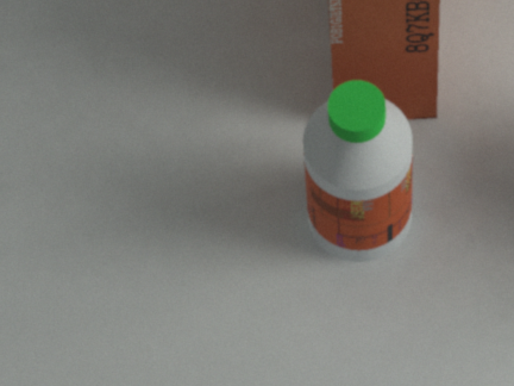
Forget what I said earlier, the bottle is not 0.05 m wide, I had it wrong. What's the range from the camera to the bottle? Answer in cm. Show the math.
Actual size ≈ 5.7 cm
Edge pixels: (305, 170), (412, 170)
Size in the image = 412 - 305 = 107 px
Focal length ≈ 2810 px
Distance = focal length × actual size / size in the image = 2810 × 5.7 / 107 = 149.7 cm
